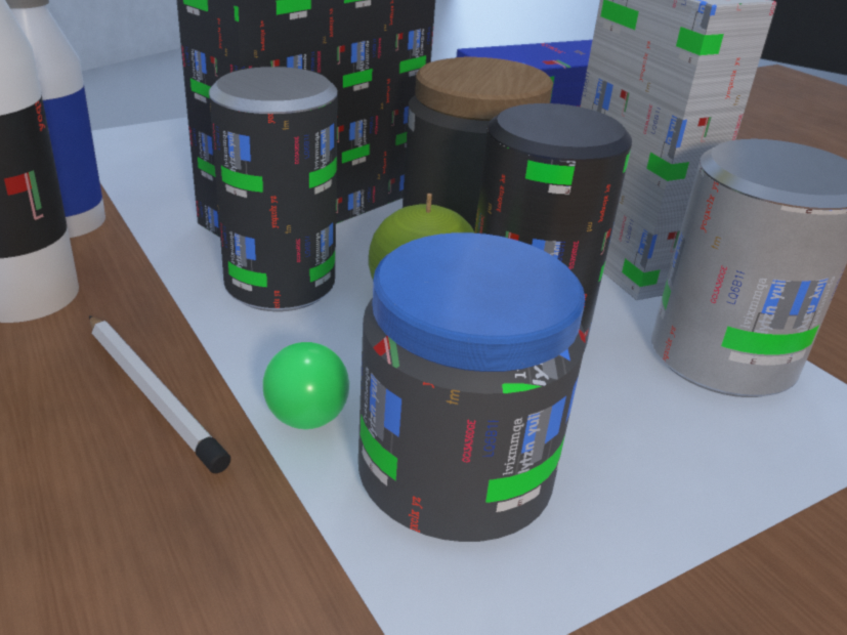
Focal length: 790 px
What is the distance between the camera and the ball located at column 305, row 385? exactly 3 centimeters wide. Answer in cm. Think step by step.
Real size ≈ 3.0 cm (from the question)
Endpoints: (262, 385), (348, 385)
Size in the image = 348 - 262 = 86 px
Depth = focal length × real size / size in the image = 790 × 3.0 / 86 = 27.6 cm
